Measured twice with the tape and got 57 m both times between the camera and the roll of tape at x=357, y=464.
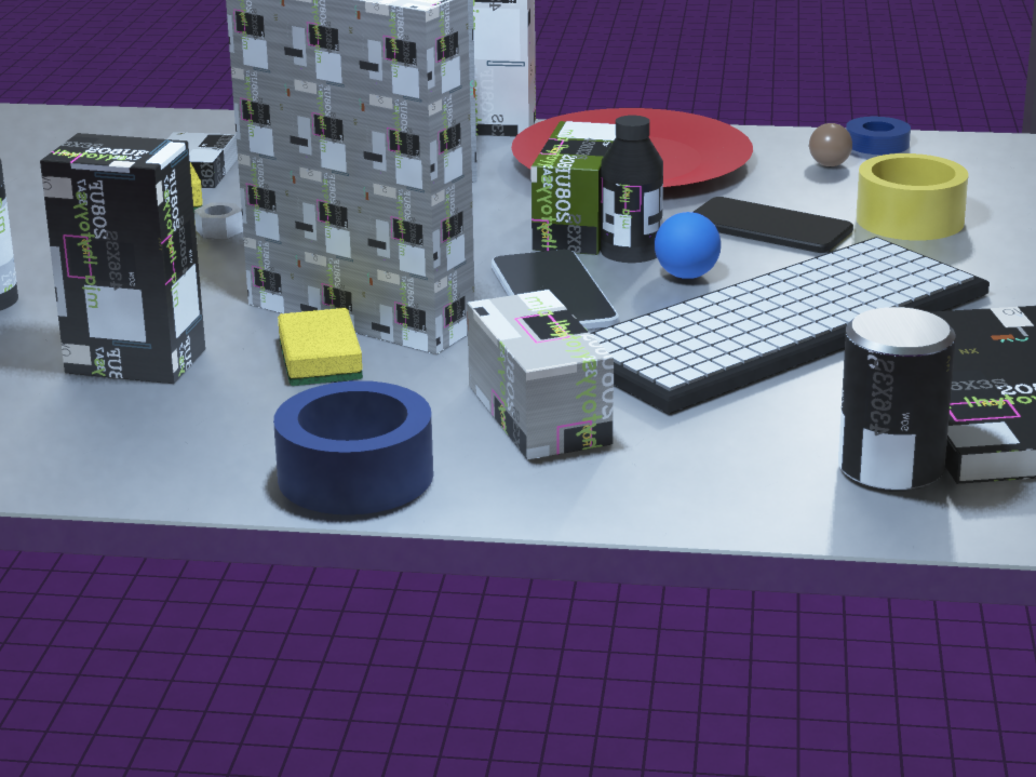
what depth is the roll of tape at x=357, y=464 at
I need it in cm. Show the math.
57 m can't be right, so I'll go by the picture.
Actual size ≈ 10.6 cm
Edge pixels: (275, 453), (432, 442)
Size in the image = √((432 - 275)² + (453 - 442)²) = 157 px
Focal length ≈ 2010 px
Distance = focal length · actual size / size in the image = 2010 · 10.6 / 157 = 135.7 cm
